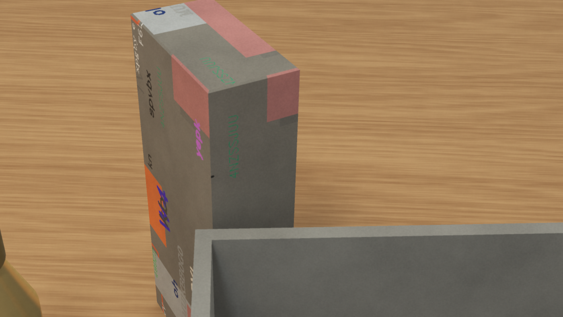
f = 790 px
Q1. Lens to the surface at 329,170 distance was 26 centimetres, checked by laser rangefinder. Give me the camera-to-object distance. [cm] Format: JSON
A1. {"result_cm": 26}

